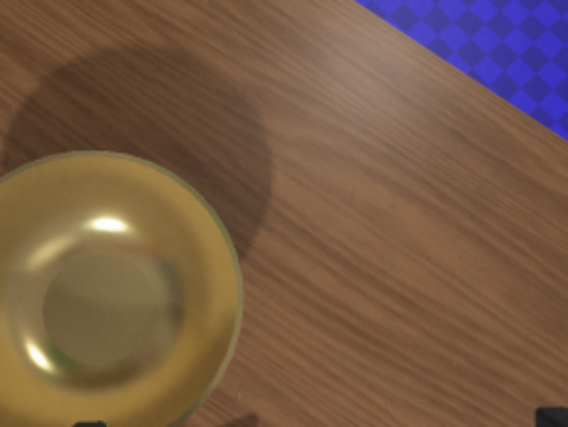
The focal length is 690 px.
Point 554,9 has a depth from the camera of 18 in.
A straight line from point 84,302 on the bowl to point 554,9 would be 14 in long.
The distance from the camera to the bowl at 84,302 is 14 in.
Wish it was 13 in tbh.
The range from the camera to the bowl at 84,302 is 14 in.
